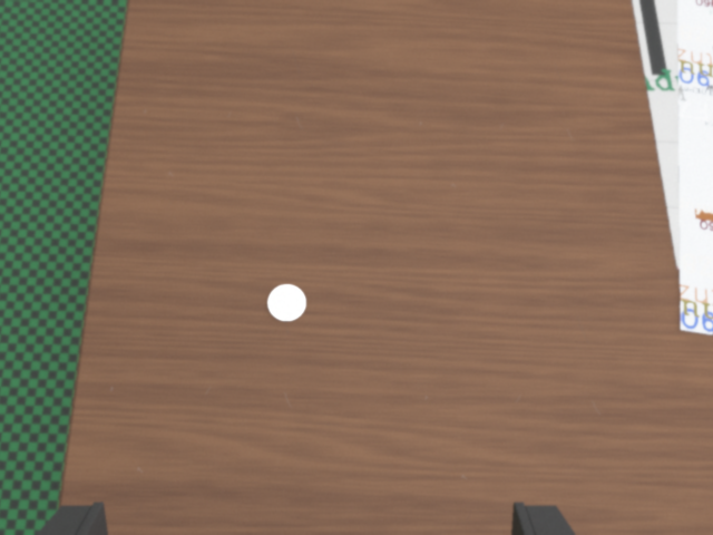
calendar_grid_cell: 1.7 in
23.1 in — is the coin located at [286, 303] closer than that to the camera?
Yes.
